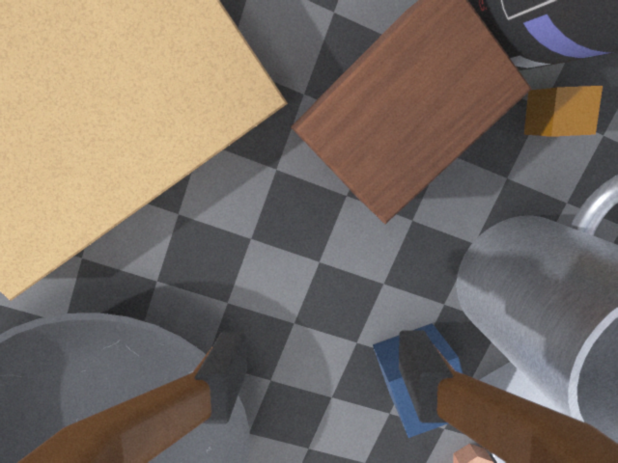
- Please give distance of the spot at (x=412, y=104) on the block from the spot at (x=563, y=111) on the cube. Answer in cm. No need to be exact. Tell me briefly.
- 8 centimeters
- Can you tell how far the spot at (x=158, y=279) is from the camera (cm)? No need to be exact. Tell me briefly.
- Maybe 20 centimeters.
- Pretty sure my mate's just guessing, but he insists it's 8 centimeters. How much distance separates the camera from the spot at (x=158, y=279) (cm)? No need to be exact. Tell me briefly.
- 20 centimeters or so.
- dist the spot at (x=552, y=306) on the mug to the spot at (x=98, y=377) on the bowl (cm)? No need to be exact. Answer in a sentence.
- It's about 21 centimeters.
